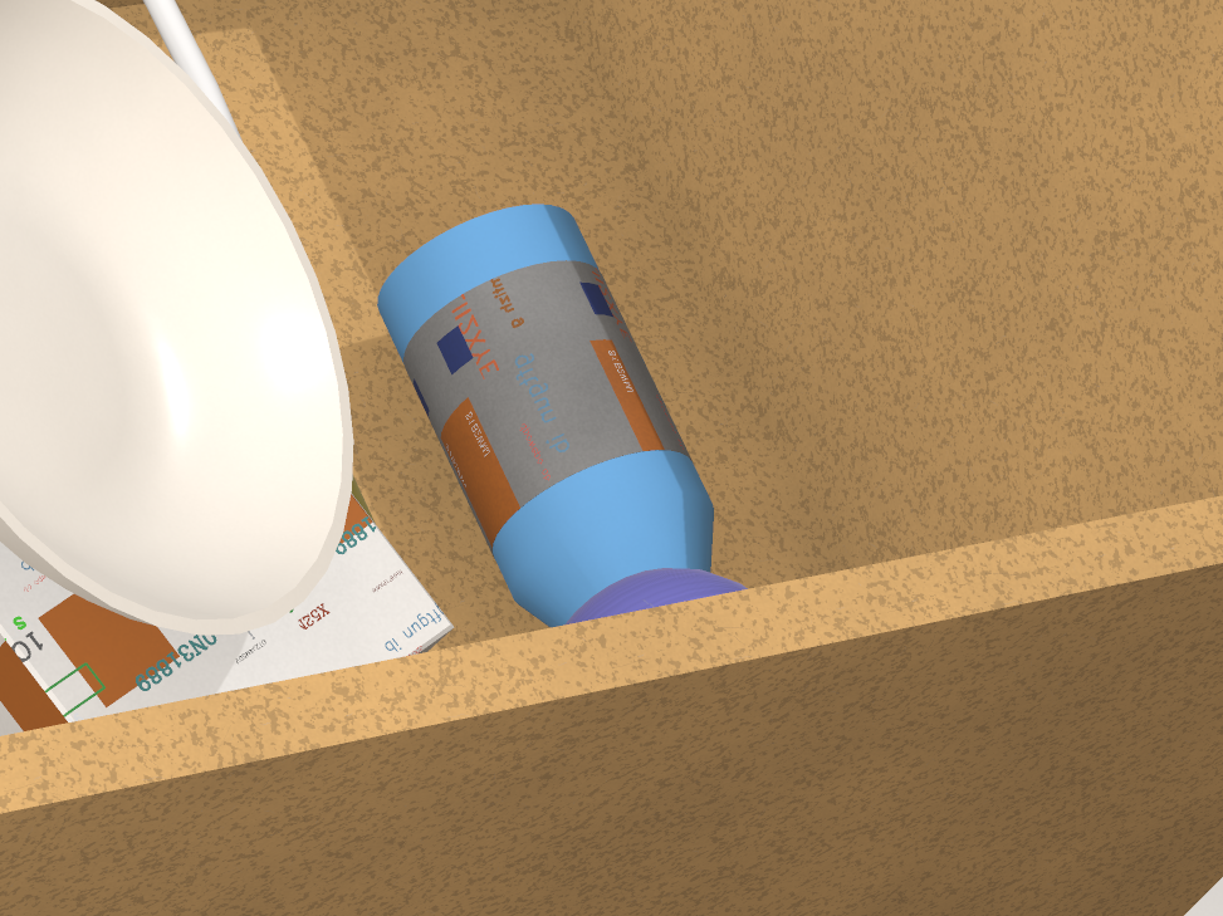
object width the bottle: 5cm
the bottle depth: 133cm
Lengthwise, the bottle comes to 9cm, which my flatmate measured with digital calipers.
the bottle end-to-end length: 9cm
